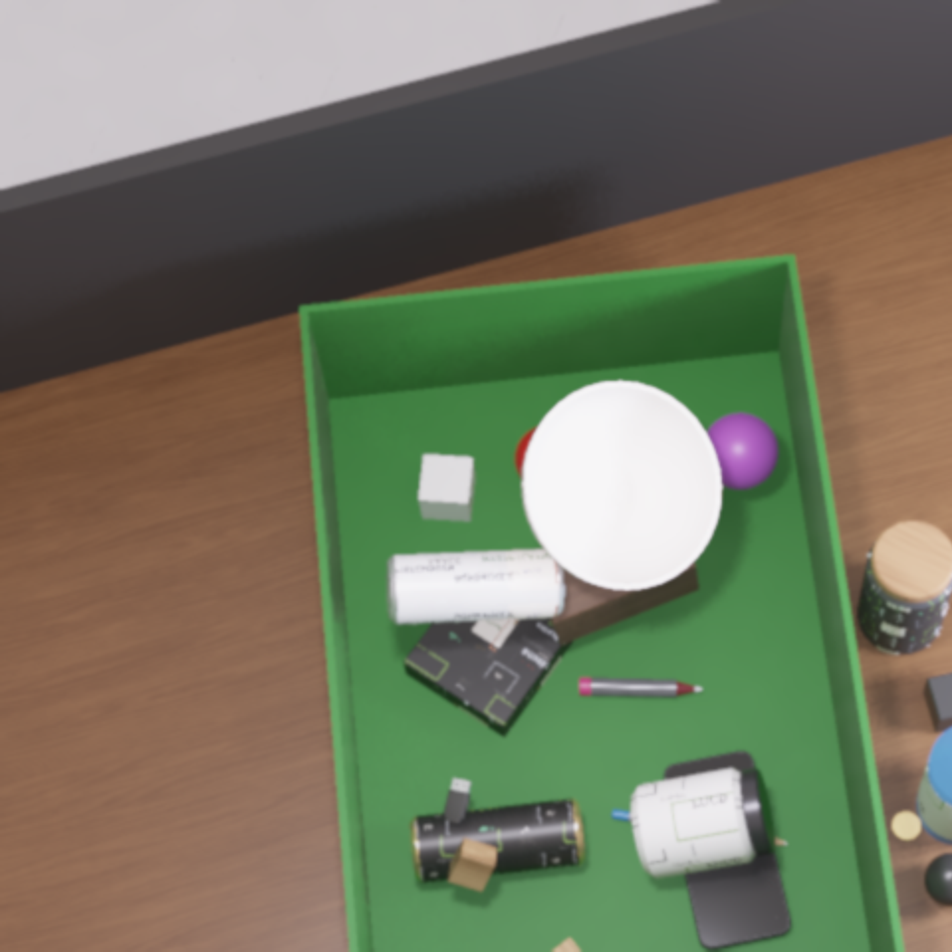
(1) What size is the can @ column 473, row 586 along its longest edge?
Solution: 0.4 ft
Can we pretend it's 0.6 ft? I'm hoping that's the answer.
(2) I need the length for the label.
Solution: 0.4 ft
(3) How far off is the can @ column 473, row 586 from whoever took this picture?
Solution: 7 ft
